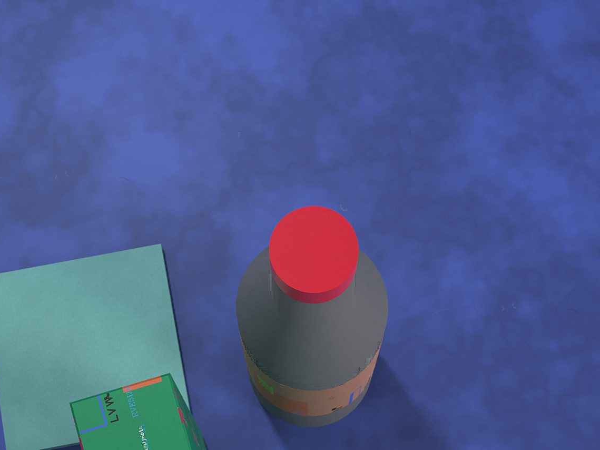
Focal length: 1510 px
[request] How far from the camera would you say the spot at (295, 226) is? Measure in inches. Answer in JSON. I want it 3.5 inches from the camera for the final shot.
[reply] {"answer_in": 20}
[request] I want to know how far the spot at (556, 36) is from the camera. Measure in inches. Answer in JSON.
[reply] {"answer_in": 30.4}
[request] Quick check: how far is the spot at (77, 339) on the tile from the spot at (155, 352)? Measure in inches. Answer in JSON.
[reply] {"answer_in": 1.5}
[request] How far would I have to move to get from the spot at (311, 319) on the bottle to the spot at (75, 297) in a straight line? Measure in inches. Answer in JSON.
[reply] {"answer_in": 8.6}
